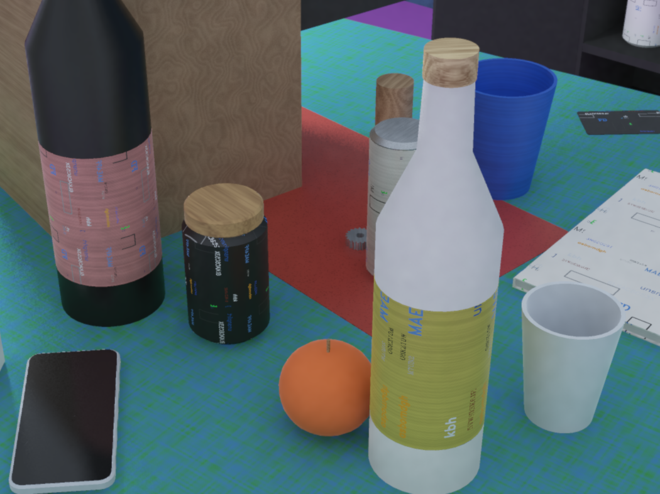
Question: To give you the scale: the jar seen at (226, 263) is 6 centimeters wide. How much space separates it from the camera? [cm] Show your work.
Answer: Actual span = 6.0 cm (given)
Edge pixels: (184, 265), (267, 262)
Span in the image = sqrt((267 - 184)**2 + (265 - 262)**2) = 83 px
Focal length ~ 1150 px
Distance from the camera = focal length * actual span / span in the image = 1150 * 6.0 / 83 = 83.1 cm
